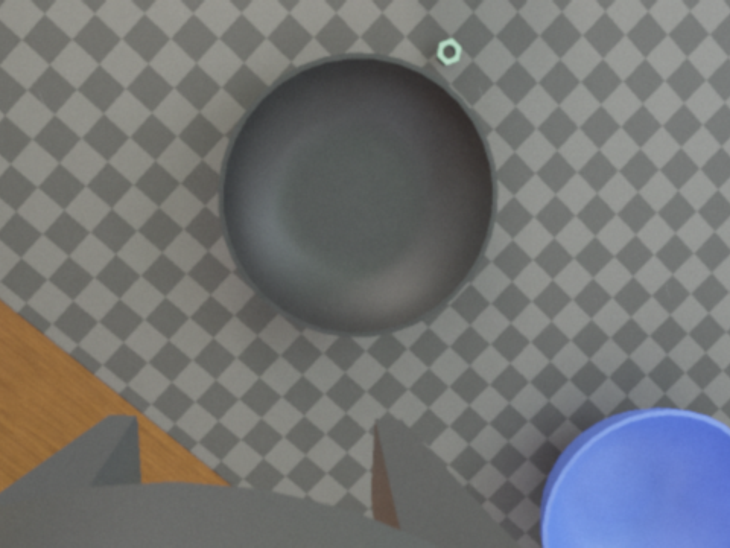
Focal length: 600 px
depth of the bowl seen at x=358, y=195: 14 inches
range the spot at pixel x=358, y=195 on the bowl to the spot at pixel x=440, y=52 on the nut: 4 inches
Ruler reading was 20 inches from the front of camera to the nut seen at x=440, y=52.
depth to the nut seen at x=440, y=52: 20 inches
